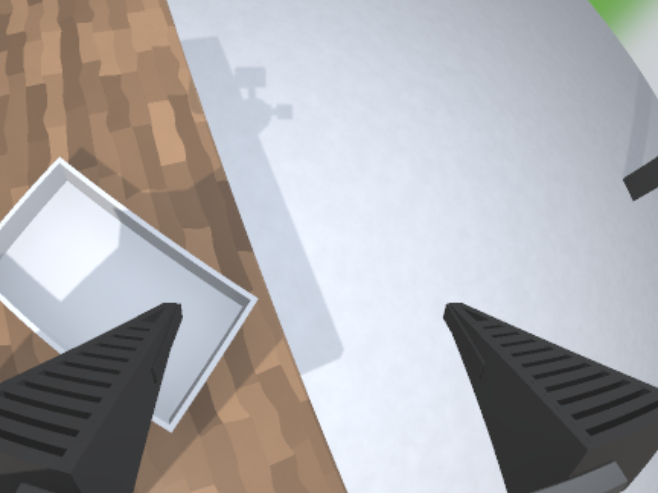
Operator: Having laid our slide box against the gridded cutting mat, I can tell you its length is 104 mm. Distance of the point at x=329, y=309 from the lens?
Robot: ~999 mm
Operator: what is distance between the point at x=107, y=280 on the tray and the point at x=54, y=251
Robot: ~28 mm
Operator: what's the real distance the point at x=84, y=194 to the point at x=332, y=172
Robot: ~994 mm
